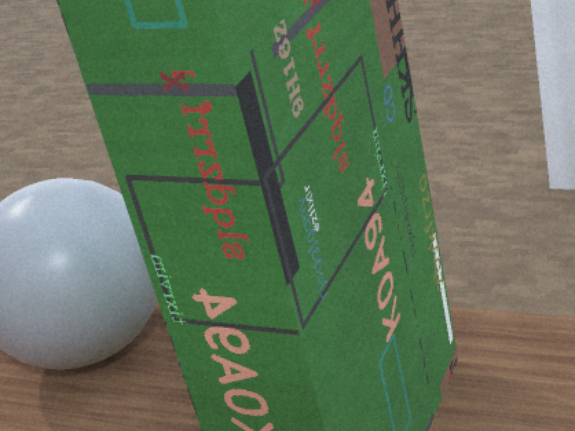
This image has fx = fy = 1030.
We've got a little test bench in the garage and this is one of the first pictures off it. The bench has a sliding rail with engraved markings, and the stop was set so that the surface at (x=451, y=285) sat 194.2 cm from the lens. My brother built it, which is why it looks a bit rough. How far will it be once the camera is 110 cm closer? 84.2 cm
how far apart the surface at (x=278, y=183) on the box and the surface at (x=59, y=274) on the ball 15.8 cm
